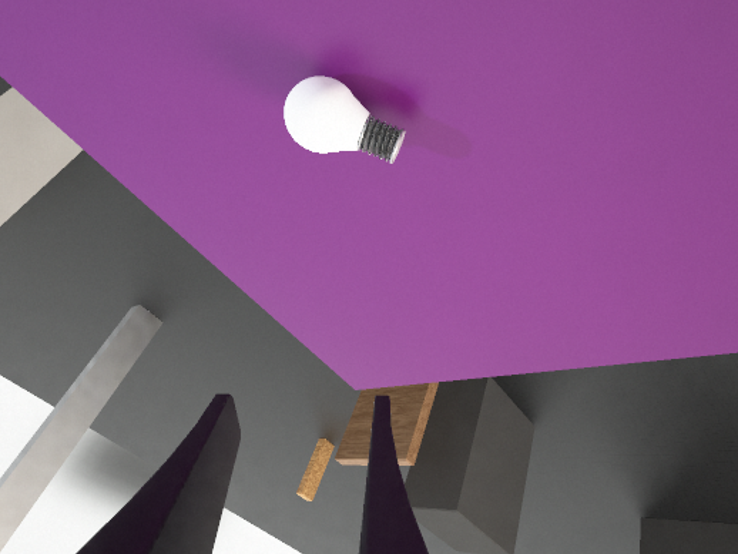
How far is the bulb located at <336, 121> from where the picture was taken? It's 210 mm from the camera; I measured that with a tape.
210 mm
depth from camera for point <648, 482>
1937 mm
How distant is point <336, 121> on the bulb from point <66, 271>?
2275 mm
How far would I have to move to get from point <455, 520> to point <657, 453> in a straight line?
744 mm
